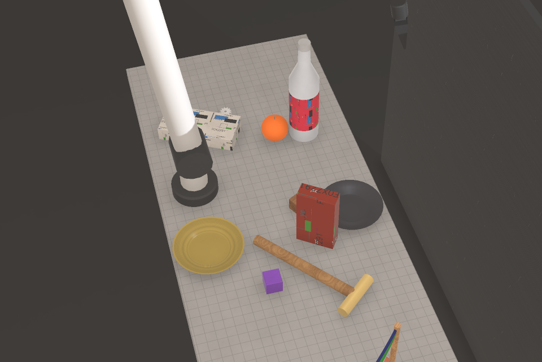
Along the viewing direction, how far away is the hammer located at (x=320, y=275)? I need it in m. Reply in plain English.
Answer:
Around 2.02 metres.
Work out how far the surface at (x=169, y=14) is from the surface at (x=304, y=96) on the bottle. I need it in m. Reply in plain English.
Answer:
About 1.65 metres apart.
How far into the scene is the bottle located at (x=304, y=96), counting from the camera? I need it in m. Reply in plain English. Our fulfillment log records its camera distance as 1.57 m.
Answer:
That's 1.57 metres.
